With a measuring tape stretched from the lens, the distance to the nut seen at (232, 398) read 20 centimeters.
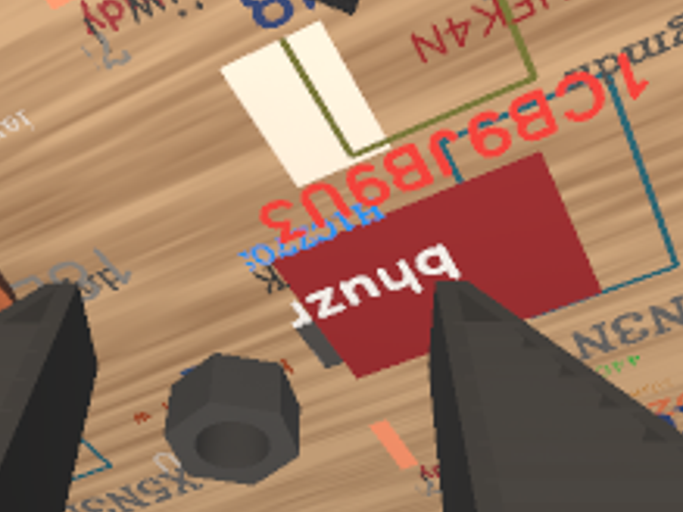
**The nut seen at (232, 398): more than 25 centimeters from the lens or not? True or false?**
false

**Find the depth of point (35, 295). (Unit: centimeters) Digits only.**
8

